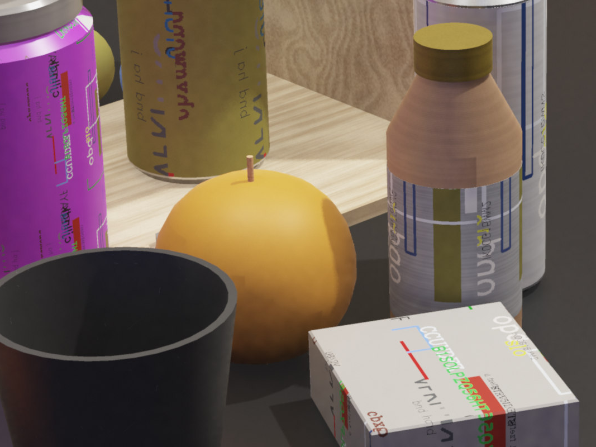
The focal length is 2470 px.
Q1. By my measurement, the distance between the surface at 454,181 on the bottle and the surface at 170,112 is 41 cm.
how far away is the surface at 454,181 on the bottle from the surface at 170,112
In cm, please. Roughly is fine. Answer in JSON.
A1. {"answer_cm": 41}

